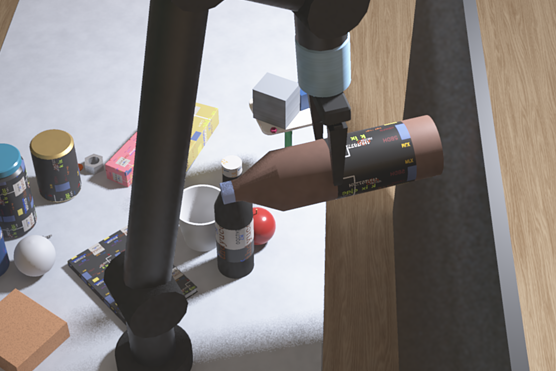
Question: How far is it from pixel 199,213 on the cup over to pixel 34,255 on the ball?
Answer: approx 0.28 meters

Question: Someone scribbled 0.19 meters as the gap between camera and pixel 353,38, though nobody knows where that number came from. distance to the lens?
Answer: Maybe 3.57 meters.

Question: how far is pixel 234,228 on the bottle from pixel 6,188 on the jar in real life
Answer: roughly 0.38 meters

